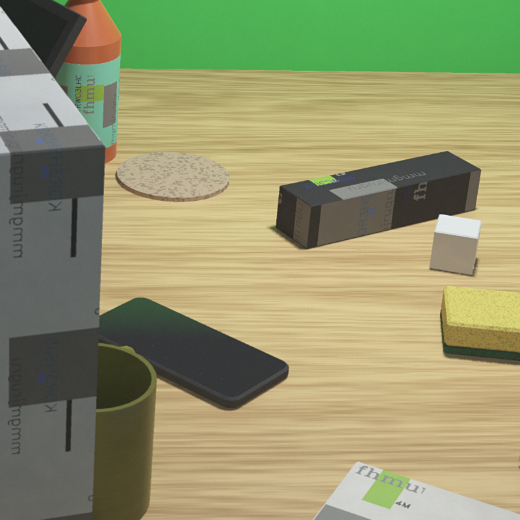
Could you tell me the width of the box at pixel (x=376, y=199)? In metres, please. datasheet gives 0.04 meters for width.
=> 0.04 meters
